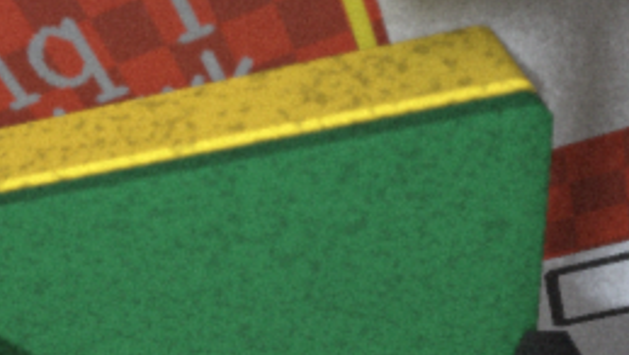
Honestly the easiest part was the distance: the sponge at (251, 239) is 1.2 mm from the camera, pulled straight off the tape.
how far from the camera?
Roughly 112 mm. The 1.2 mm figure must have the wrong number or unit.
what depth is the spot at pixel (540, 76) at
132 mm
